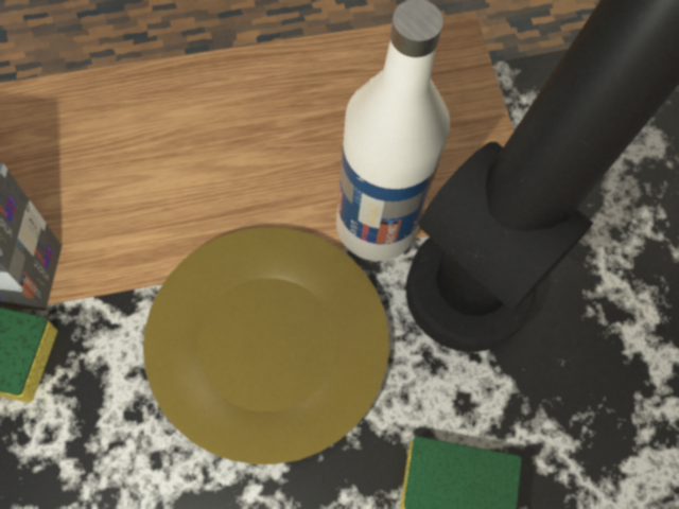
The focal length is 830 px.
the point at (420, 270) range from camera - 72.3 centimeters
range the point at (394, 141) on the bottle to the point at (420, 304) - 18.6 centimeters
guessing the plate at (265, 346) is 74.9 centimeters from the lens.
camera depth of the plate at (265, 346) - 72.5 centimeters
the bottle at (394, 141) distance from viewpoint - 57.5 centimeters
